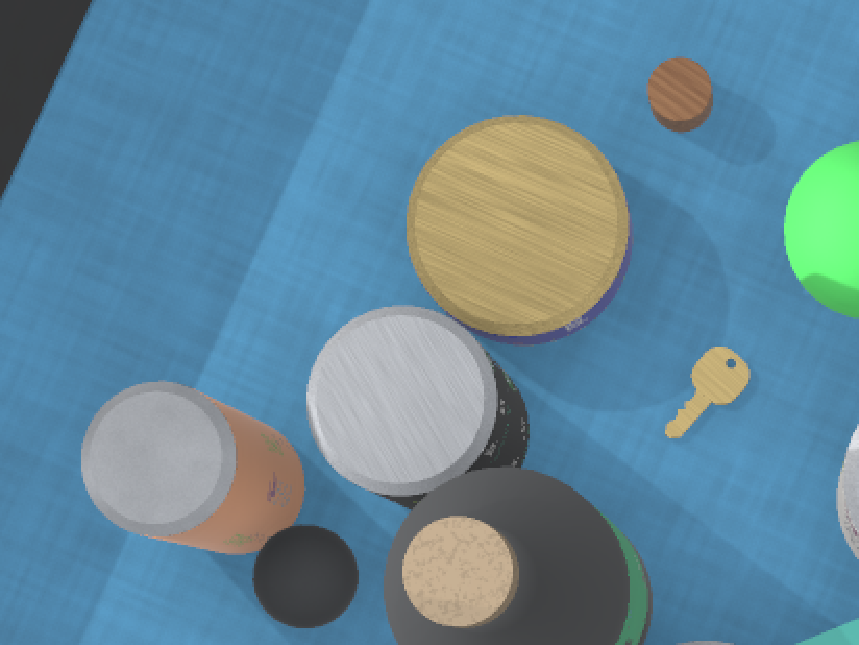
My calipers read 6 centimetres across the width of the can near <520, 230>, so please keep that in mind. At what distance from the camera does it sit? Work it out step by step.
Actual size ≈ 6.0 cm (given)
Edges: (407, 229), (630, 229)
Size in pixels = 630 - 407 = 223 px
Focal length ≈ 2560 px
Depth = focal length × actual size / size in pixels = 2560 × 6.0 / 223 = 68.9 cm
